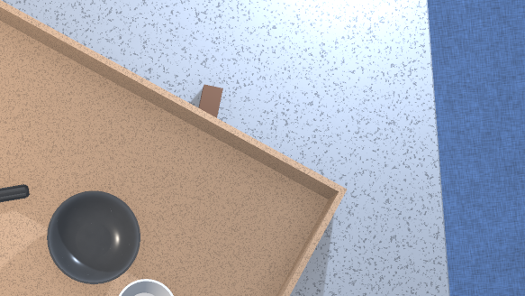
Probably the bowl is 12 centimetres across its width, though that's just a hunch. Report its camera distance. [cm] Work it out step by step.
True span ~ 13.0 cm
Edge pixels: (47, 237), (140, 237)
Span in pixels = 140 - 47 = 93 px
Focal length ~ 2070 px
Depth = focal length * true span / span in pixels = 2070 * 13.0 / 93 = 289.4 cm
